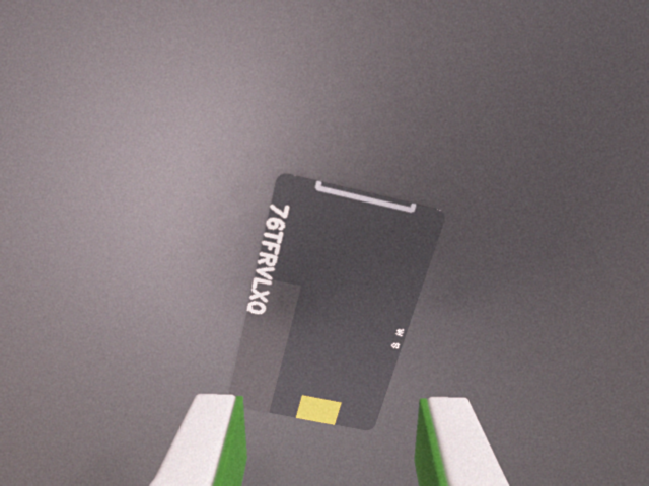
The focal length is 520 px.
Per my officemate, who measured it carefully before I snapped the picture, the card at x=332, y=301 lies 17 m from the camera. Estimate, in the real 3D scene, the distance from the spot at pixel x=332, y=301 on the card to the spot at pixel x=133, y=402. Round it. approximately 8cm
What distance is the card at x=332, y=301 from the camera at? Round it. That 17 m doesn't fit this picture. I'd estimate 17cm.
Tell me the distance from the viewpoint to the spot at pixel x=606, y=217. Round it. approximately 17cm
